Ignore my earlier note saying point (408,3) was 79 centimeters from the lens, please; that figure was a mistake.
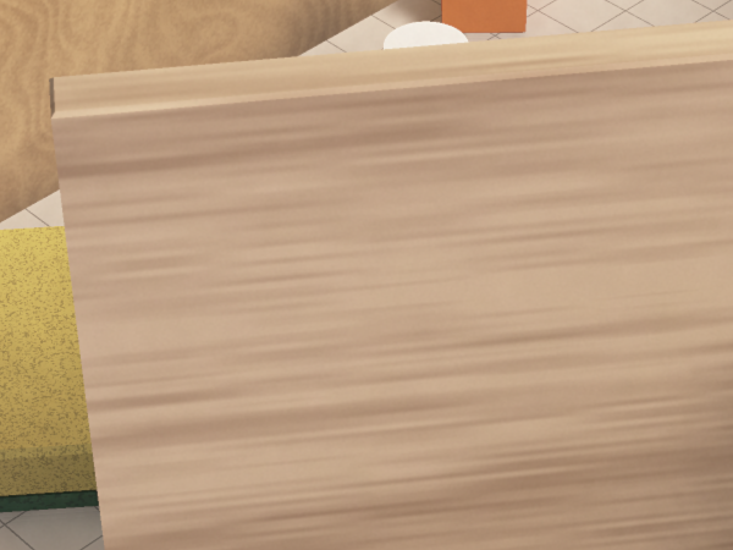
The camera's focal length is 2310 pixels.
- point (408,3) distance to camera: 87.4 centimeters
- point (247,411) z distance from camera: 53.8 centimeters
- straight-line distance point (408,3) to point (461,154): 38.6 centimeters
